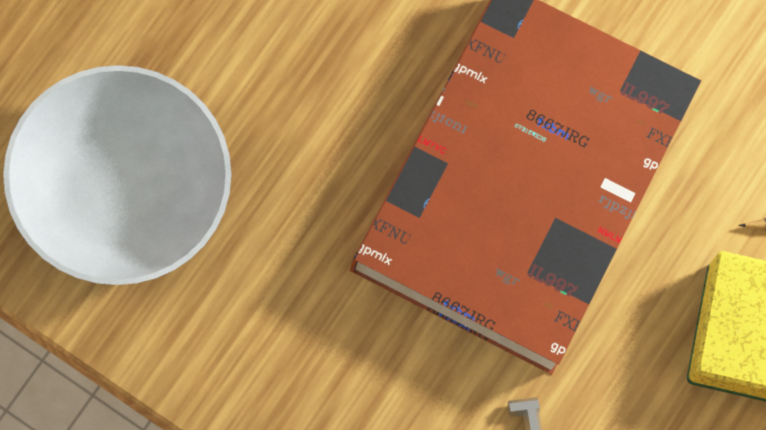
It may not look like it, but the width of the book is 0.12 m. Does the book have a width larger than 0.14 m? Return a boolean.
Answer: False
